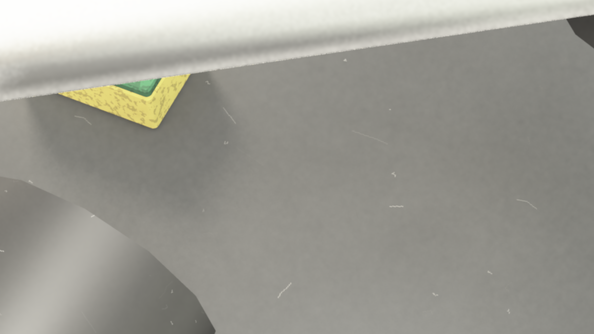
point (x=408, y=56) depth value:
57.6 centimeters
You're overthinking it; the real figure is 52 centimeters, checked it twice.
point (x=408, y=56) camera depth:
52 centimeters
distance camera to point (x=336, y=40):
24 centimeters
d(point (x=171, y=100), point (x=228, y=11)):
28.5 centimeters
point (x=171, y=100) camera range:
50.1 centimeters
